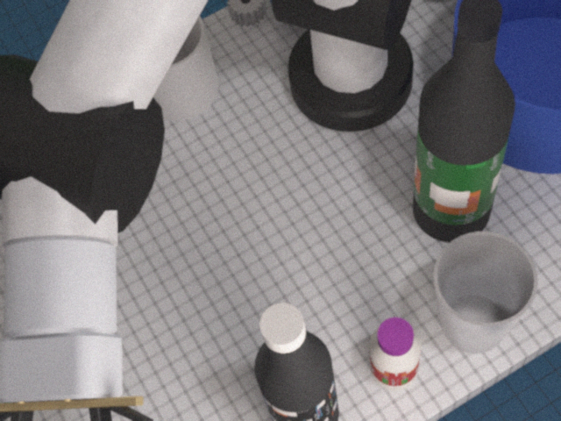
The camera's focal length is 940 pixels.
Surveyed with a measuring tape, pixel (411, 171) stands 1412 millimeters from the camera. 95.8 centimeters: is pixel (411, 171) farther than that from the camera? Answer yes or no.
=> Yes.
